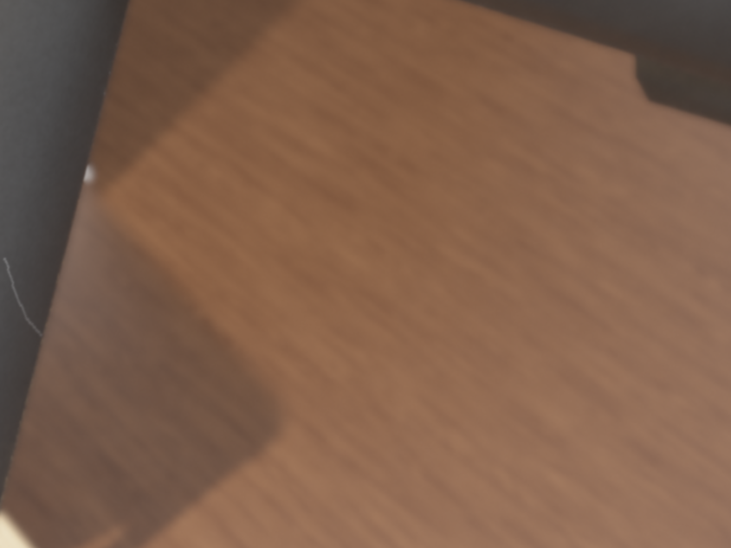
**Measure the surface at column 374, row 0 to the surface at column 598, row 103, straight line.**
Roughly 49.4 cm.

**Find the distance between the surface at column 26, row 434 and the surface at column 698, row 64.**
Roughly 154.1 cm.

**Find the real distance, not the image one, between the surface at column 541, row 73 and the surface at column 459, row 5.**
Roughly 25.6 cm.

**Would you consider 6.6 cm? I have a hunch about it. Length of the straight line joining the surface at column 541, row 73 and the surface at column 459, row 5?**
Roughly 25.6 cm.

